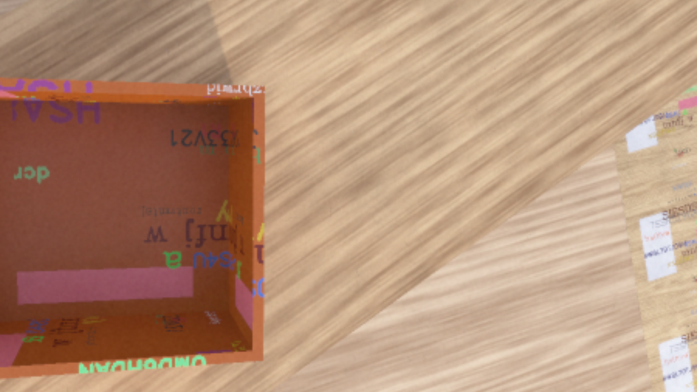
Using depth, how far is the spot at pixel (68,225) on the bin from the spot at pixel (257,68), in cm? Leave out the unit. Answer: 11.4
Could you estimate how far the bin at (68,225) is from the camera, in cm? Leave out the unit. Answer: 31.1
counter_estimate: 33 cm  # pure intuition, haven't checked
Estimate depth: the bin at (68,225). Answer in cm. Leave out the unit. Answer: 31.1
